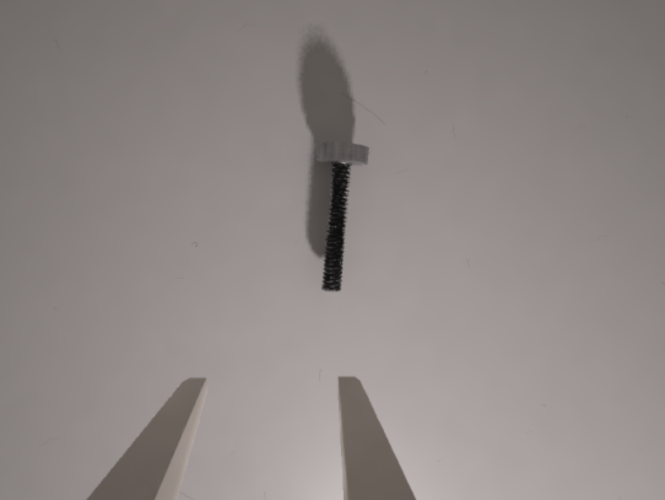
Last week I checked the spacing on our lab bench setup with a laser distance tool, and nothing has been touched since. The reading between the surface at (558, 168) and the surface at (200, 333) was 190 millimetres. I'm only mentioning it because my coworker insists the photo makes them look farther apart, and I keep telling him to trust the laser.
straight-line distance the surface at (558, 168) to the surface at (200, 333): 190 millimetres
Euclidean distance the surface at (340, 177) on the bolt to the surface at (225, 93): 60 millimetres
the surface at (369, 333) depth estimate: 192 millimetres
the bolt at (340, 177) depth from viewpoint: 165 millimetres
